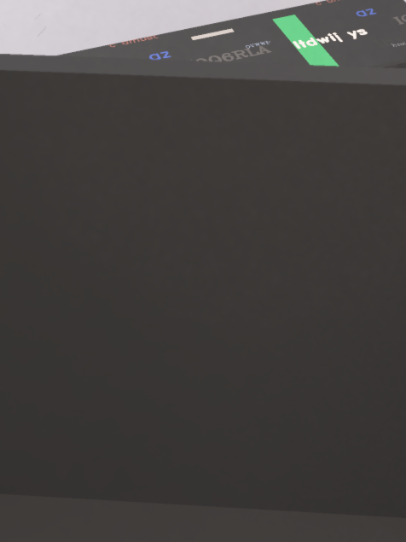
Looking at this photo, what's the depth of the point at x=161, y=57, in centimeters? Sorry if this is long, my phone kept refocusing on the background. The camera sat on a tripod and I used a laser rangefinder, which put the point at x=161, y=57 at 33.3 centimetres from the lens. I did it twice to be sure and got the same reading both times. The depth is 33.3 centimetres.
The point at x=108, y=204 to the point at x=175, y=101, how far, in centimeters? 2.4 centimetres
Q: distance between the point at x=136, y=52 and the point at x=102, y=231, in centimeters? It comes to 14.1 centimetres.
